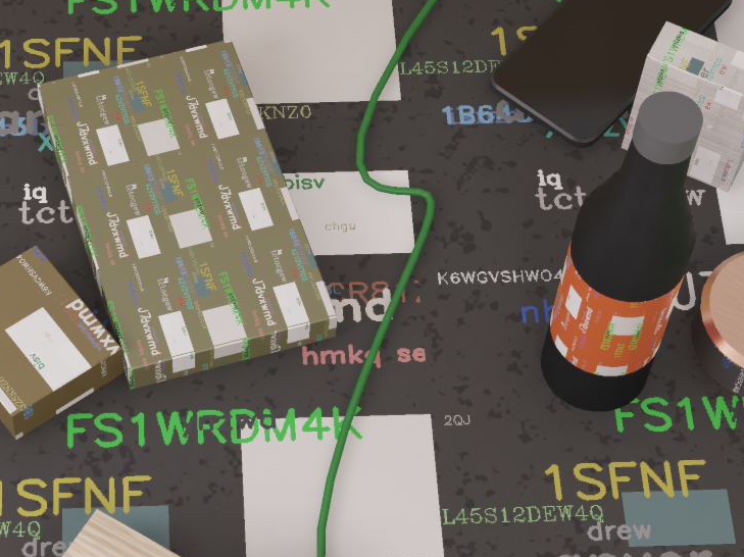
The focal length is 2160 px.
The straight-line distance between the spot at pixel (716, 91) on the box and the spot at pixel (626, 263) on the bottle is 18 cm.
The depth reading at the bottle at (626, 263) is 107 cm.
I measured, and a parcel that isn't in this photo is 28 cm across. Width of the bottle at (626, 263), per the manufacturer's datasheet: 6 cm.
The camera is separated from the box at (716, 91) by 124 cm.
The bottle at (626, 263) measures 6 cm across.
